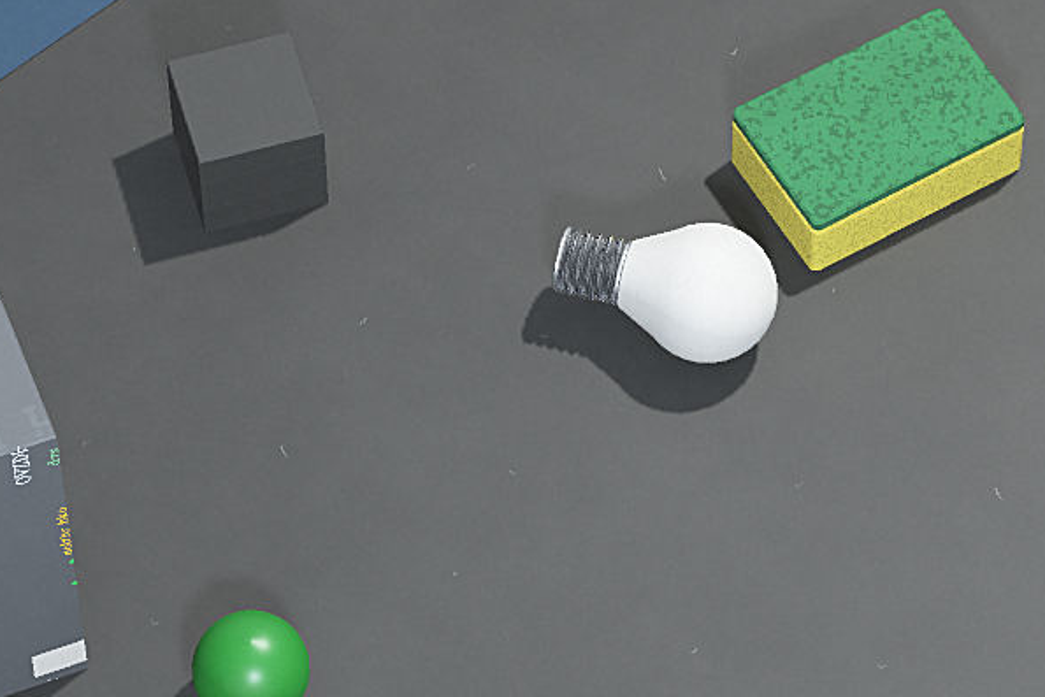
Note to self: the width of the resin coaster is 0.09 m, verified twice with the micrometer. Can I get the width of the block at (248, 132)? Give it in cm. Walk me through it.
Depth ≈ 237.8 cm
Edge pixels: (179, 148), (317, 114)
Apparent size = √((317 − 179)² + (148 − 114)²) = 142 px
Focal length ≈ 6260 px
Physical size = depth × apparent size ÷ focal length = 237.8 × 142 ÷ 6260 = 5.4 cm
